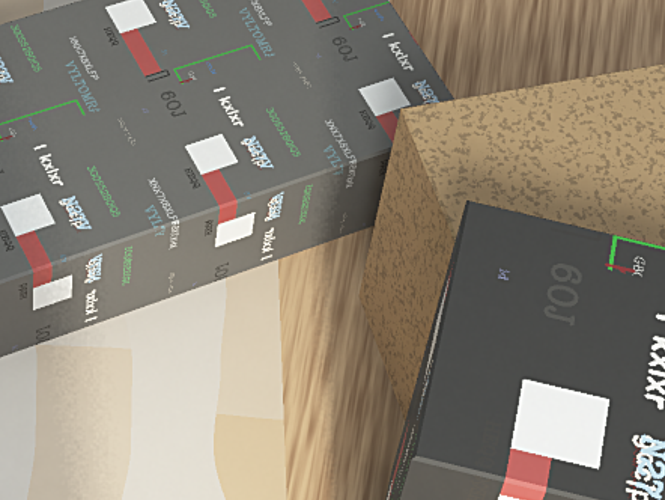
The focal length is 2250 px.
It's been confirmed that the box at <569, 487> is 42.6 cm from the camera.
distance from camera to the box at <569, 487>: 42.6 cm
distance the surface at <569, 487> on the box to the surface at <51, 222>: 17 cm
